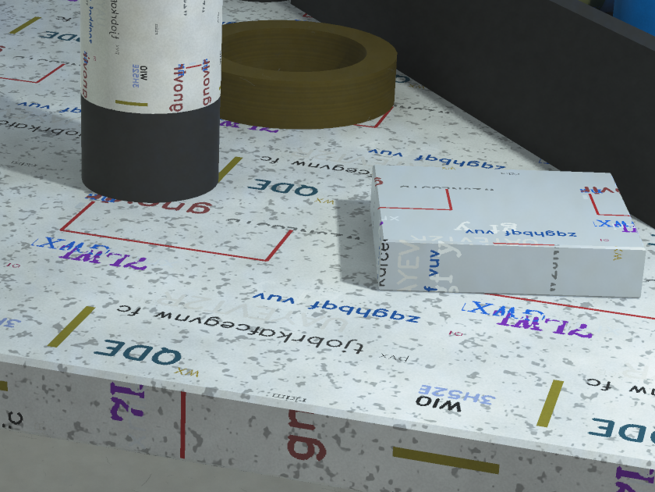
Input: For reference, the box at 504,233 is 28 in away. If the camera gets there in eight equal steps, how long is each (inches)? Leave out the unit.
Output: 3.5
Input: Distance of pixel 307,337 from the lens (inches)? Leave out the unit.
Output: 26.3
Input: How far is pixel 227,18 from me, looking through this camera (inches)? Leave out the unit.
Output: 41.4
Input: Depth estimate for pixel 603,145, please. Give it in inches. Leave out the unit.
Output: 31.8
